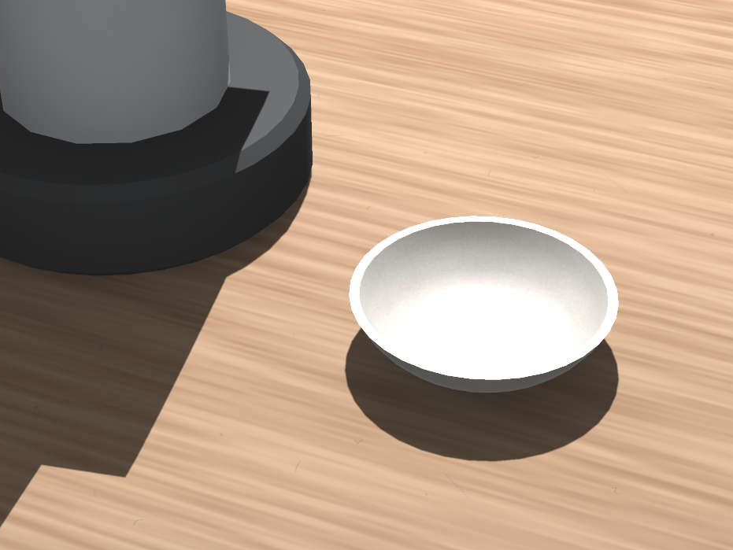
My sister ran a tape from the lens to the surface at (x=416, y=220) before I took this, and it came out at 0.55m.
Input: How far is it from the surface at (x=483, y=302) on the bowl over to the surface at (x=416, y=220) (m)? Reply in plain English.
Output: Straight line: 0.055m.
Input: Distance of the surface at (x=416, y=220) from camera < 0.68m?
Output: yes
